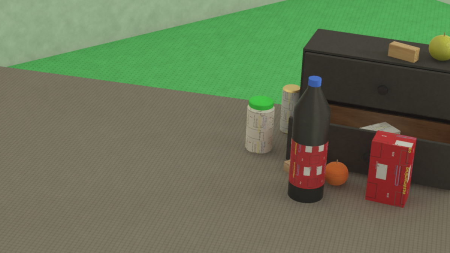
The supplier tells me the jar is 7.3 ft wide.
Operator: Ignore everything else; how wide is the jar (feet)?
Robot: Roughly 0.2 ft. The 7.3 ft figure must have the wrong number or unit.
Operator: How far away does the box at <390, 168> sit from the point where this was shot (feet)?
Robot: 7.1 ft
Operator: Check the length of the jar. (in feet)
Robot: 0.5 ft
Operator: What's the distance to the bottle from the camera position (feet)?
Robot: 7 ft
